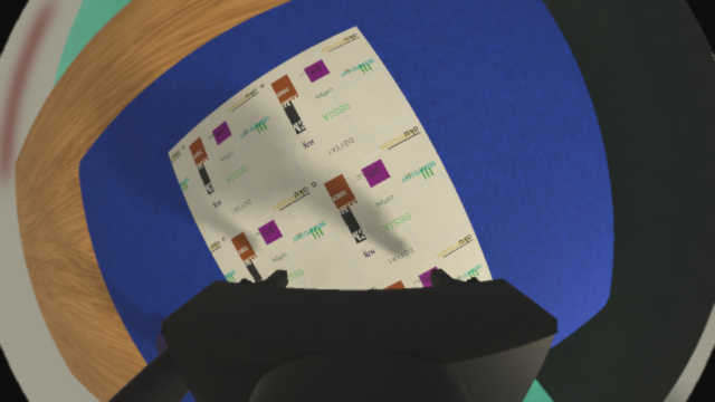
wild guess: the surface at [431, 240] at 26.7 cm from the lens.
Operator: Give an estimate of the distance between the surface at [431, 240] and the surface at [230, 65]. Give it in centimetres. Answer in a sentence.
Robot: The 3D distance between the surface at [431, 240] and the surface at [230, 65] comes to 23.1 cm.
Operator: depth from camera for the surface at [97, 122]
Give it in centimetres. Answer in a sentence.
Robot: Along the camera's viewing axis, the surface at [97, 122] is 18.3 cm out.
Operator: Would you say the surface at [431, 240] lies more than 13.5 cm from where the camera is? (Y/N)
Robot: Y
